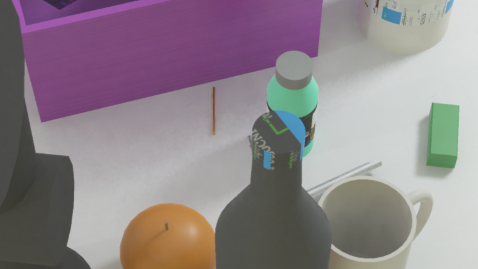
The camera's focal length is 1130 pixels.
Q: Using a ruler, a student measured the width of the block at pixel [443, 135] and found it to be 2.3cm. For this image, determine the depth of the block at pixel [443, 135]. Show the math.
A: True size ≈ 2.3 cm (as stated)
Endpoints: (428, 134), (457, 136)
Size in the image = sqrt((457 - 428)^2 + (136 - 134)^2) = 29 px
Depth = focal length * true size / size in the image = 1130 * 2.3 / 29 = 89.6 cm
